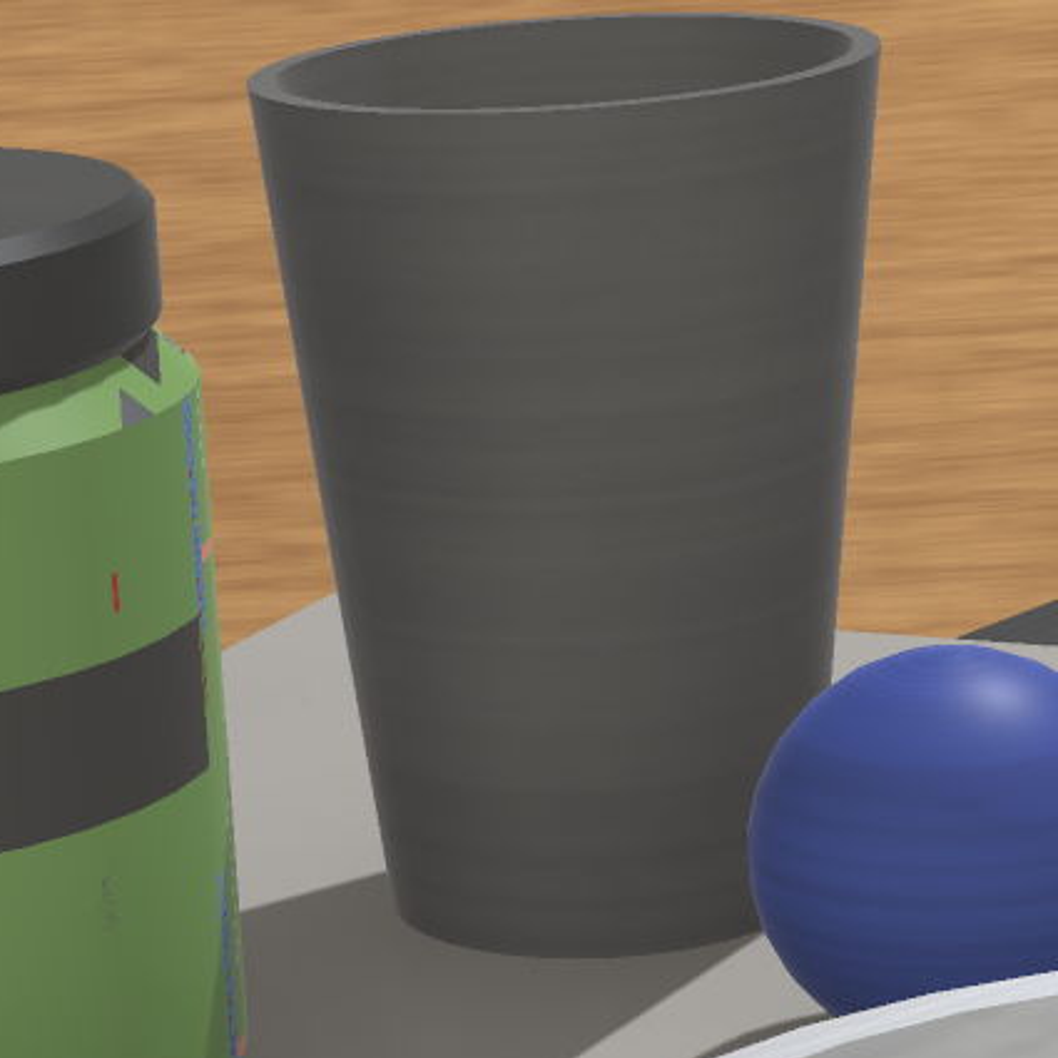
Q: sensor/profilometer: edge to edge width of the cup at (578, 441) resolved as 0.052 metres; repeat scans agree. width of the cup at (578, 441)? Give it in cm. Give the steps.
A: Real size = 5.2 cm (as stated)
Answer: 5.2 cm
